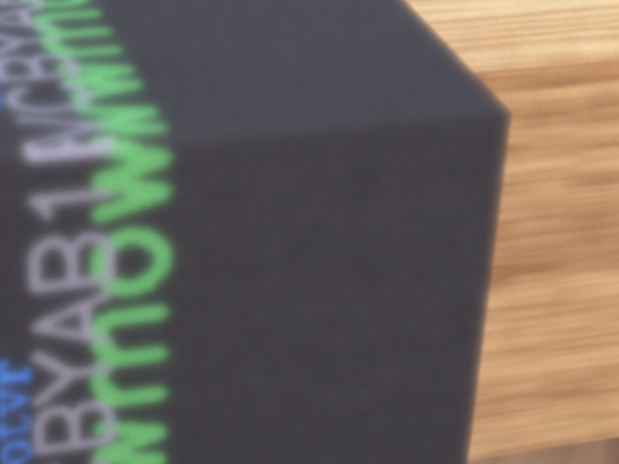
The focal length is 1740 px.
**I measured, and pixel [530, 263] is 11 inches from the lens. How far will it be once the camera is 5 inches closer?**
6 inches

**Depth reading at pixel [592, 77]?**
~10.4 inches

